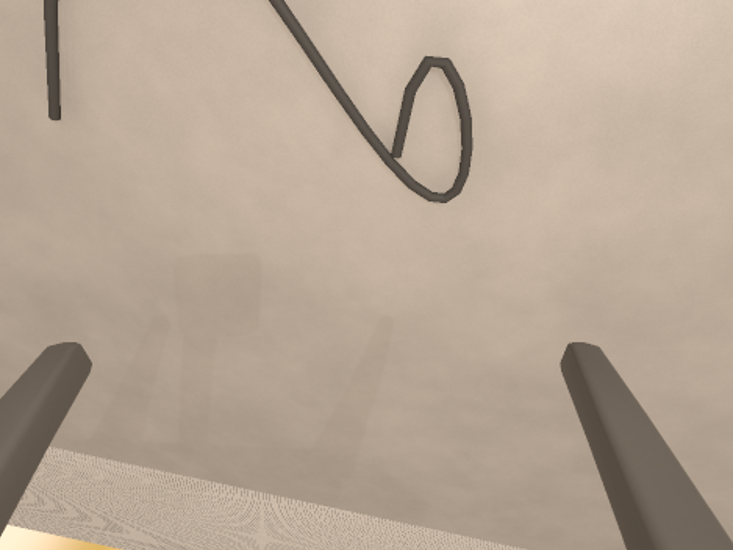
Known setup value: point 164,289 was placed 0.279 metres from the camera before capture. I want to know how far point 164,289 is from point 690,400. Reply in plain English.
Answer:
Measured in 3D, the distance from point 164,289 to point 690,400 is 0.31 metres.
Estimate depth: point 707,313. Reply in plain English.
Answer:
The depth of point 707,313 is 0.23 metres.
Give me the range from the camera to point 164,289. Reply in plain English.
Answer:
The camera is separated from point 164,289 by 0.279 metres.
